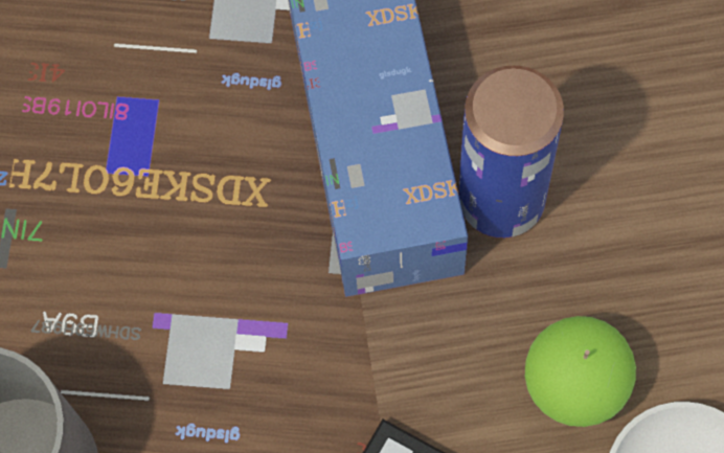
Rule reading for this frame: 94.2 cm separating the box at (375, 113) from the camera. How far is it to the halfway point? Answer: 47.1 cm
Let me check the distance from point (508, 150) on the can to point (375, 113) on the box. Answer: 11 cm
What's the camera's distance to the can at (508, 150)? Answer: 86.1 cm
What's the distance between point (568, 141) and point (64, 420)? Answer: 35.7 cm
